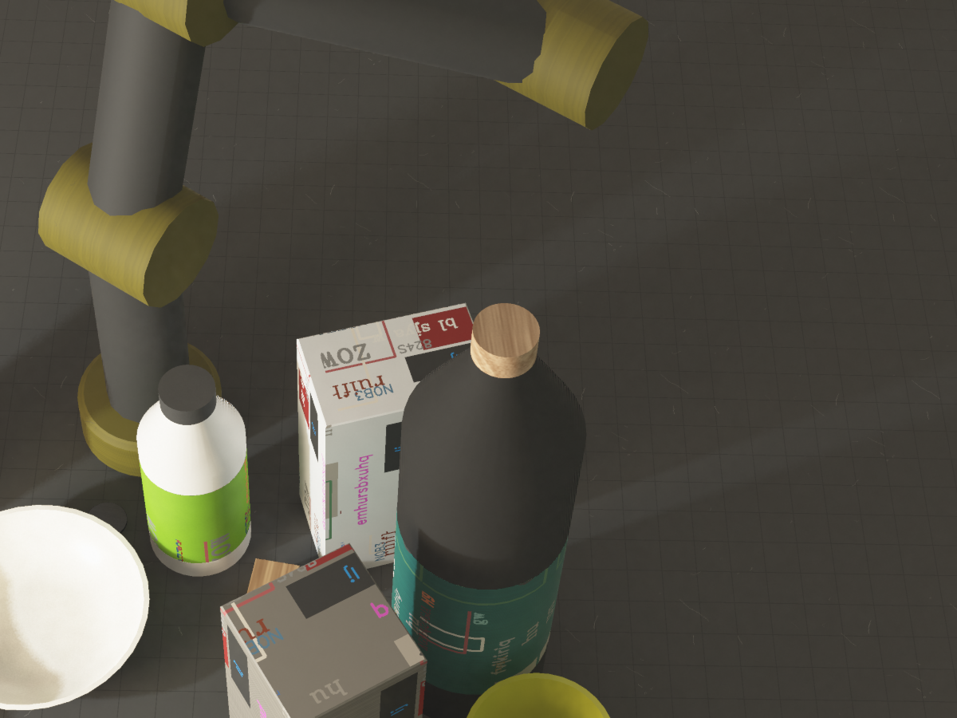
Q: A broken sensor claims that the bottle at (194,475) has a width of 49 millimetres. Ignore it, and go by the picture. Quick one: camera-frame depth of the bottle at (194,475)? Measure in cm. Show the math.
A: True span ≈ 5.7 cm
Opposite edges: (142, 477), (246, 463)
Span in the image = sqrt((246 - 142)^2 + (477 - 463)^2) = 105 px
Focal length ≈ 2040 px
Distance from the camera = focal length * true span / span in the image = 2040 * 5.7 / 105 = 110.7 cm
